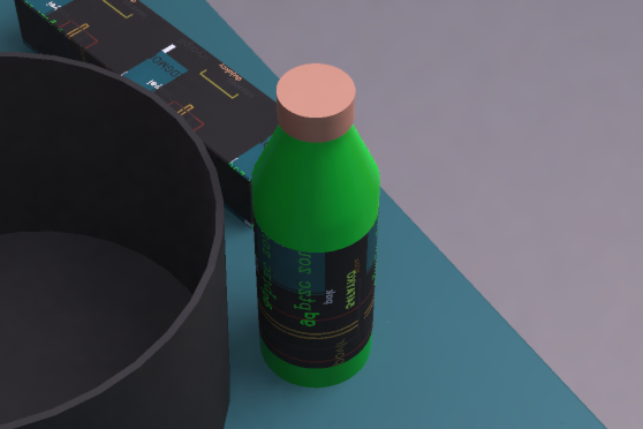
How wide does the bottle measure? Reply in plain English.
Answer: The bottle measures 50 mm across.
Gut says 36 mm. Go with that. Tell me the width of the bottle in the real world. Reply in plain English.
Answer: The bottle measures 50 mm across.
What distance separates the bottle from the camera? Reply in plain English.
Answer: The scene depth at the bottle is 545 mm.
